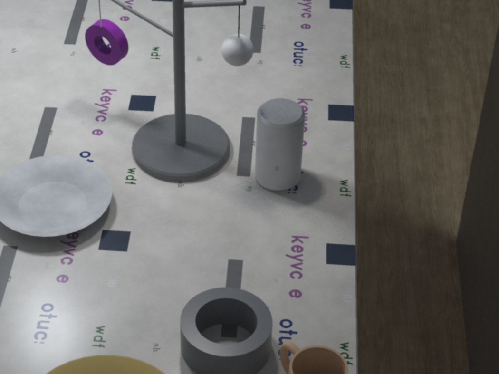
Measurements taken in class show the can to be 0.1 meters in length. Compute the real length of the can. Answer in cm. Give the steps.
Physical size = 10.0 cm (given)
So the length is 10.0 cm.
